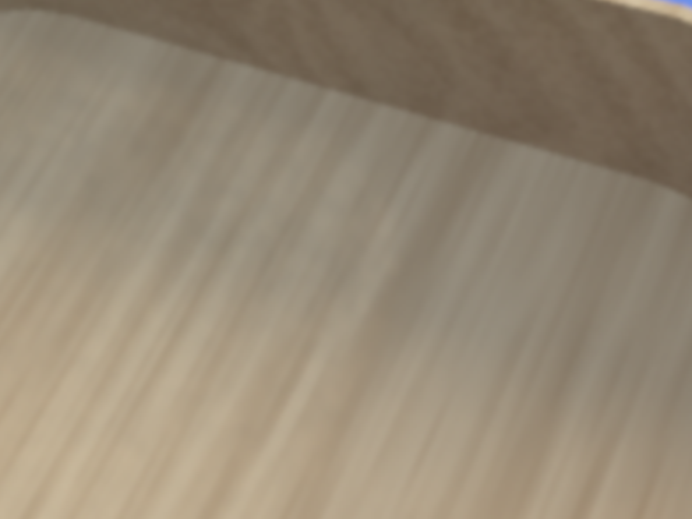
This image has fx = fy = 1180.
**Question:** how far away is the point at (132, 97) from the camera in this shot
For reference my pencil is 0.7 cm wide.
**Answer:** approx. 25.7 cm

